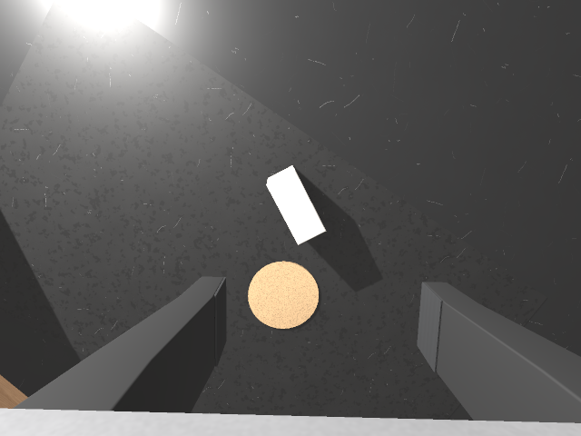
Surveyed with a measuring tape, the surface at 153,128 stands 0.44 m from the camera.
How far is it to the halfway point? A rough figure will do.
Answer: 0.22 m
